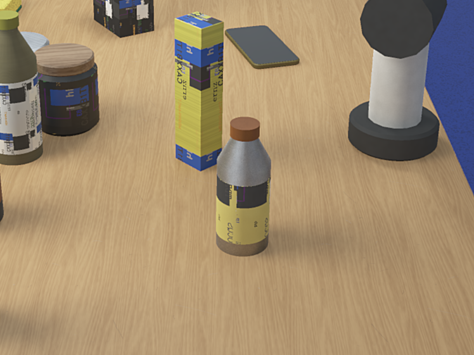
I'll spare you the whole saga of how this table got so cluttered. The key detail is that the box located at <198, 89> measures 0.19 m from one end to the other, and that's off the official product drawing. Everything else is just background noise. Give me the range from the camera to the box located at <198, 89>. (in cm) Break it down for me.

Actual span ~ 19.0 cm (as stated)
Endpoints: (198, 12), (198, 170)
Apparent span = 170 - 12 = 158 px
Focal length ~ 980 px
Distance = focal length * actual span / apparent span = 980 * 19.0 / 158 = 117.8 cm
